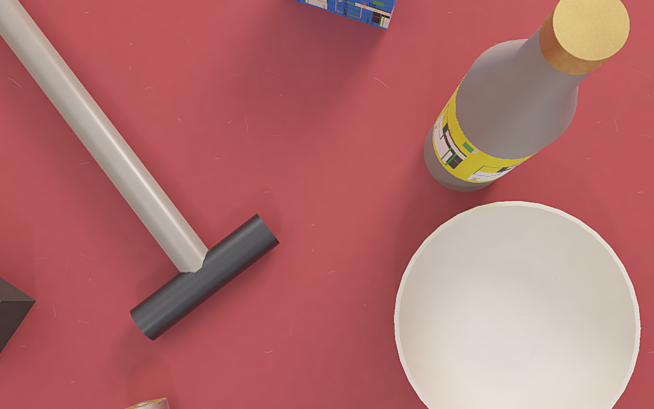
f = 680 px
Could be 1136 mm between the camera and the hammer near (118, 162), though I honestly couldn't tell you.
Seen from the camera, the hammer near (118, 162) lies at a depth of 467 mm.
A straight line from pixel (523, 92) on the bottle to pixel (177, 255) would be 256 mm long.
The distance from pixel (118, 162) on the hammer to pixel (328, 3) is 189 mm.
